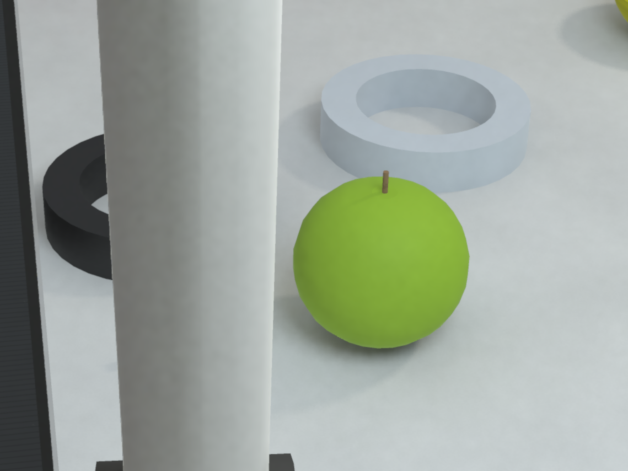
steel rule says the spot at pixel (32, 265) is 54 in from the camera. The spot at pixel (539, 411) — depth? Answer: 24 in.
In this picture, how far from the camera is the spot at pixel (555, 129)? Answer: 31.4 in.
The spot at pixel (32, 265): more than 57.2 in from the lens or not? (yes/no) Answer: No.
